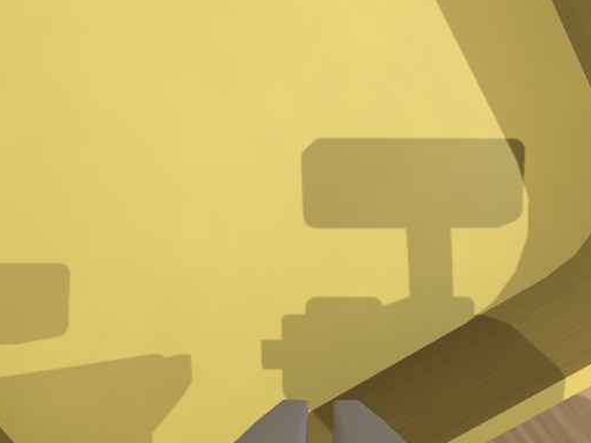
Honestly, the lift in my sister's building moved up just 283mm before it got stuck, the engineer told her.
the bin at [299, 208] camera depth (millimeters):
187
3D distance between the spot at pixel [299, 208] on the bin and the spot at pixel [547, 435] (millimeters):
166
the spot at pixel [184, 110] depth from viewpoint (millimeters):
182
